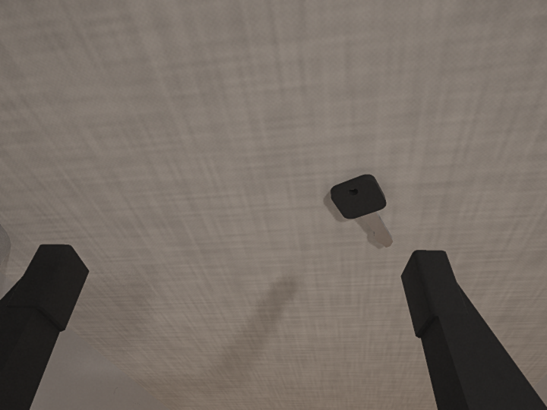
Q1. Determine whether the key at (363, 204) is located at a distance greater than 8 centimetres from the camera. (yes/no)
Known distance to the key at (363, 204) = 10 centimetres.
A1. Yes

